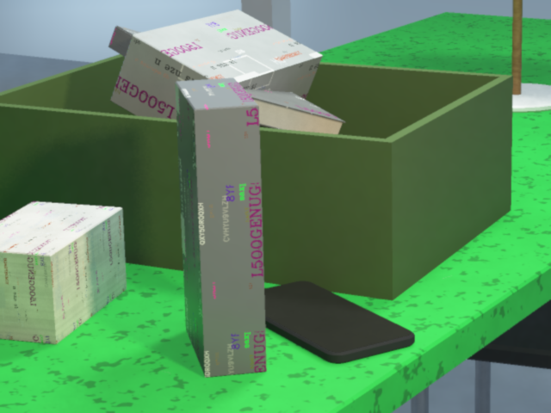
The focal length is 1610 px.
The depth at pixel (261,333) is 1045 millimetres.
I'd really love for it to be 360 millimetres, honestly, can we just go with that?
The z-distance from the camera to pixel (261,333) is 1045 millimetres.
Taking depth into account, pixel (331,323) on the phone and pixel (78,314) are 181 millimetres apart.
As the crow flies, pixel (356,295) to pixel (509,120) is 267 millimetres.
